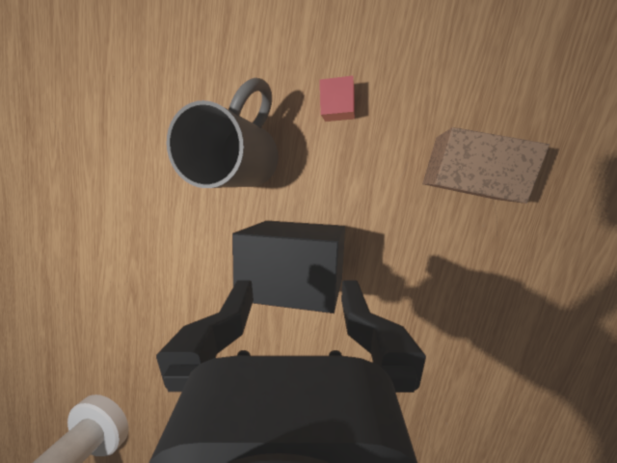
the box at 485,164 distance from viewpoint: 216 millimeters
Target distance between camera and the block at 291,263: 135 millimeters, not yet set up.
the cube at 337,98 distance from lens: 249 millimeters
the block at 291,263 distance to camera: 225 millimeters
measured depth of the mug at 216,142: 289 millimeters
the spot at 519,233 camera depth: 266 millimeters
